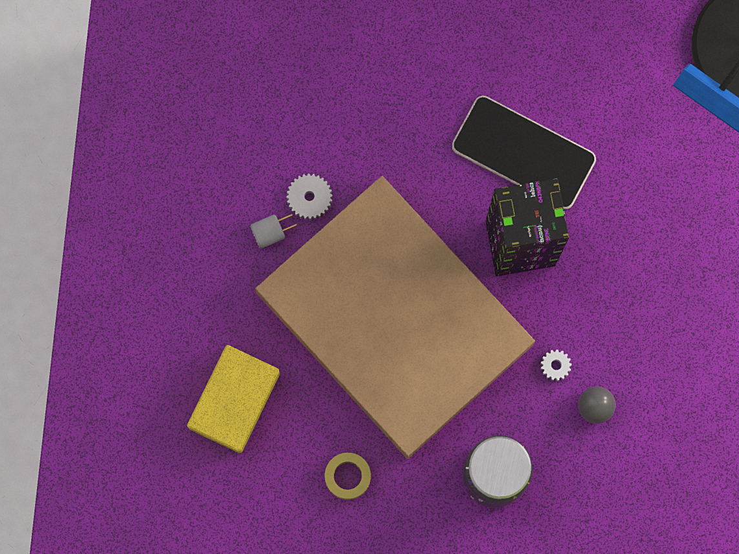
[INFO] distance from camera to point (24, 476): 3.72 metres
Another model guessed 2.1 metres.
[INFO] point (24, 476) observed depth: 3.72 metres
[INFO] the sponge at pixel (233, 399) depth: 2.82 metres
